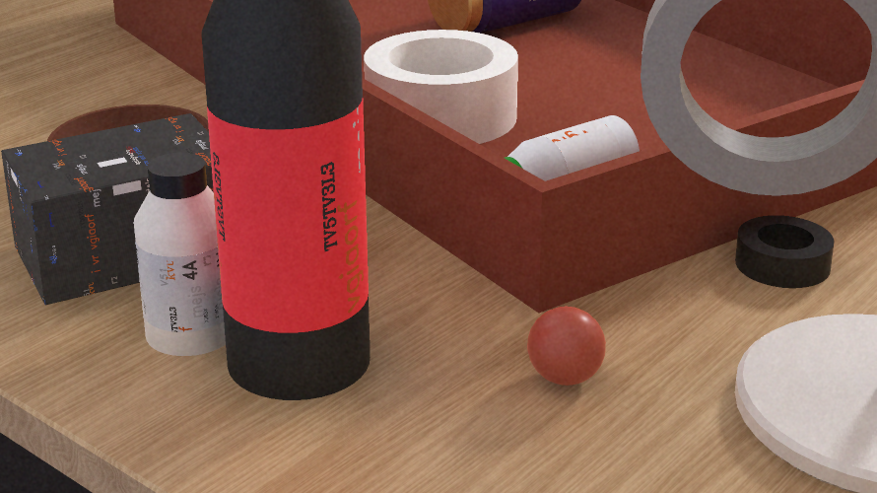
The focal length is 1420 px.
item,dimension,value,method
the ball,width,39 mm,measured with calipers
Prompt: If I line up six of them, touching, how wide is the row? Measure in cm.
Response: 23.4 cm

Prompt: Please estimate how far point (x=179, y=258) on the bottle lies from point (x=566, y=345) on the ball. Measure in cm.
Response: ~20.4 cm

